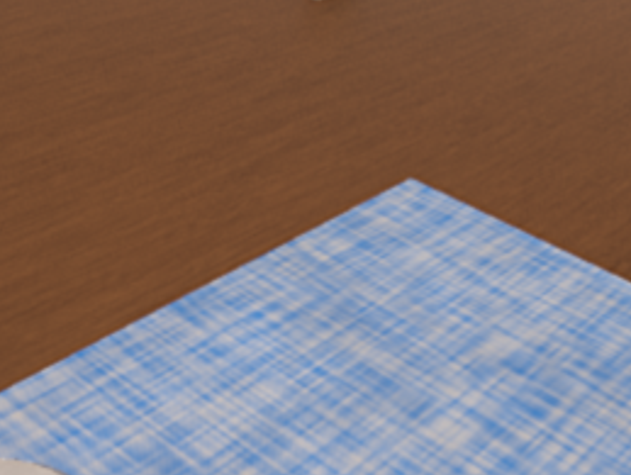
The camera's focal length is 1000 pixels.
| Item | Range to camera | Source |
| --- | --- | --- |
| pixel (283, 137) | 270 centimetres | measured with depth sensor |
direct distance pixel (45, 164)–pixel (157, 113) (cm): 40.6
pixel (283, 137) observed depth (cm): 270
